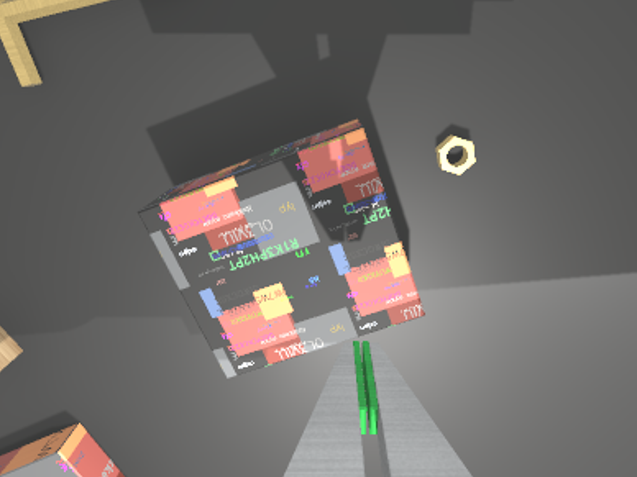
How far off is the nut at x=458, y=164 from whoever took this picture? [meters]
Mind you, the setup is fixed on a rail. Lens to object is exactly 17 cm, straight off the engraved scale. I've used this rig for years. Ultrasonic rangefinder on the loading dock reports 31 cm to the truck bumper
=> 0.17 meters
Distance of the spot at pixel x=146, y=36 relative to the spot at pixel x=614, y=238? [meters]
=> 0.193 meters
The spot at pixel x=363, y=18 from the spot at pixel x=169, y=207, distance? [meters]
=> 0.091 meters
